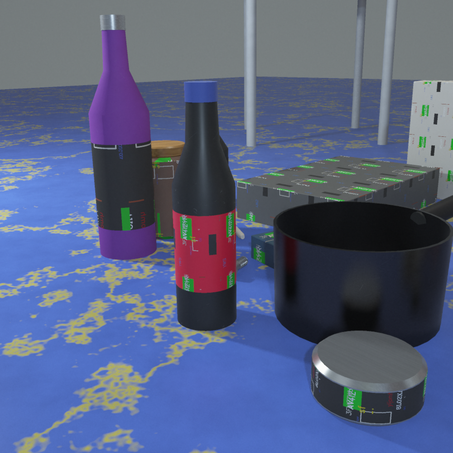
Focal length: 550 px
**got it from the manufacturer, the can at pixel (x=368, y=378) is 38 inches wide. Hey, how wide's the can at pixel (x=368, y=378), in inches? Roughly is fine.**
It looks closer to 3 inches, so I'd double-check that 38 inches.

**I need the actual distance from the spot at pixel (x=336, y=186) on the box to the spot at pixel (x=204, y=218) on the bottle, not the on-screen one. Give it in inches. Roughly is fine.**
About 15 inches.

